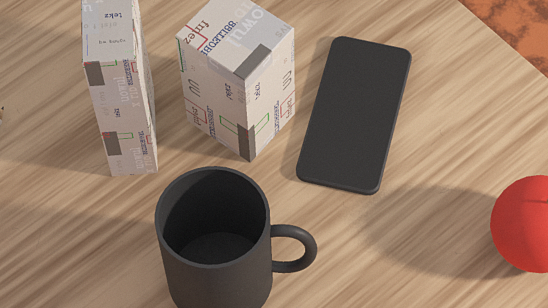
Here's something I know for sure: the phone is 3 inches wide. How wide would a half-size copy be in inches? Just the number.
1.5

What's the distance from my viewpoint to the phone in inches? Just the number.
46.1

